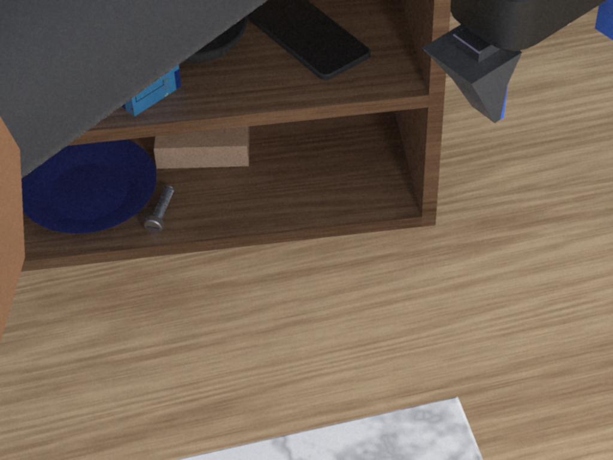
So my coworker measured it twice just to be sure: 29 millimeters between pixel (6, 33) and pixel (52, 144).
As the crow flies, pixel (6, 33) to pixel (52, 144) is 29 millimeters.
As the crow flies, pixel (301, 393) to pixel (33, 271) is 360 millimeters.
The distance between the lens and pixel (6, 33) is 215 millimeters.
